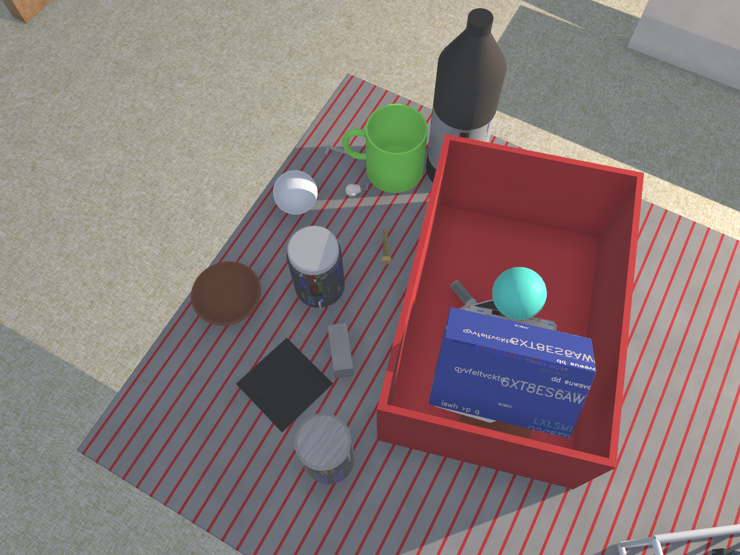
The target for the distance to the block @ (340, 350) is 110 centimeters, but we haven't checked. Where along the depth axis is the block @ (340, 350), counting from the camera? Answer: 90.8 centimeters
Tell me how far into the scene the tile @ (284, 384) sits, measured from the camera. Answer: 92.3 centimeters
